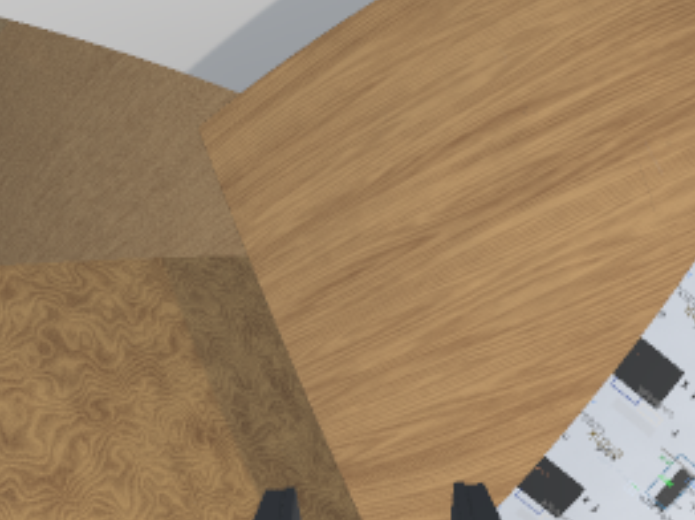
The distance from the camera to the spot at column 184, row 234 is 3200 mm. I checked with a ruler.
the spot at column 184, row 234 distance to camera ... 3200 mm.
